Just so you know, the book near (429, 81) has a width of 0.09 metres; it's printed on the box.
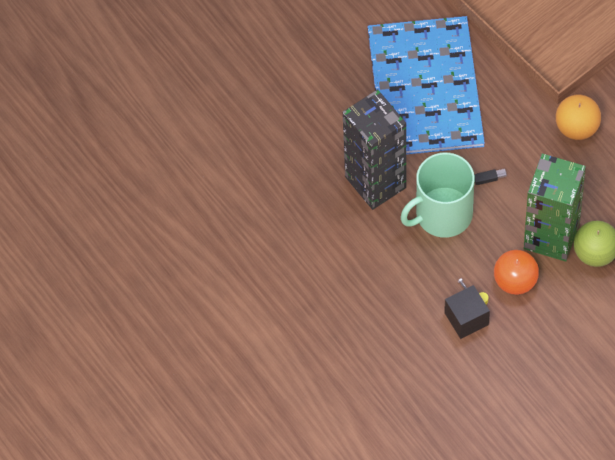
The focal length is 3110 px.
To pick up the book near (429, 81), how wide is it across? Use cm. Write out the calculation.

True size: about 9.0 cm (given)
Answer: 9.0 cm
